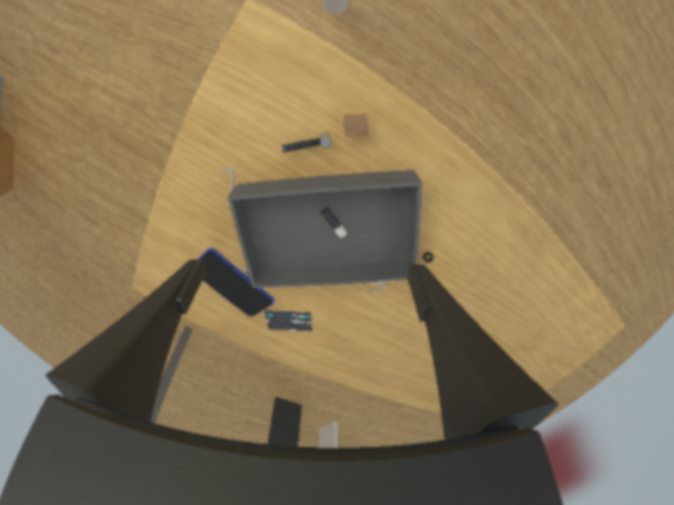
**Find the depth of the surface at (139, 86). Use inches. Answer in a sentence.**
In camera coordinates, the surface at (139, 86) has a depth of 41.2 inches.

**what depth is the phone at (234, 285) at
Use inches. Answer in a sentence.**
Seen from the camera, the phone at (234, 285) lies at a depth of 19.7 inches.

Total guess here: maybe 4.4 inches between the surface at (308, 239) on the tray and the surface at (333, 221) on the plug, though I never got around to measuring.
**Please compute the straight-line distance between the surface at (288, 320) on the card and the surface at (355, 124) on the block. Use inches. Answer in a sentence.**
As the crow flies, the surface at (288, 320) on the card to the surface at (355, 124) on the block is 14.5 inches.

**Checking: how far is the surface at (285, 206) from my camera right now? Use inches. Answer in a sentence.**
The range from the camera to the surface at (285, 206) is 16.6 inches.

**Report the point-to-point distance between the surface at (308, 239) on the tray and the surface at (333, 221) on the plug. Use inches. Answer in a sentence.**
The 3D distance between the surface at (308, 239) on the tray and the surface at (333, 221) on the plug comes to 2.1 inches.

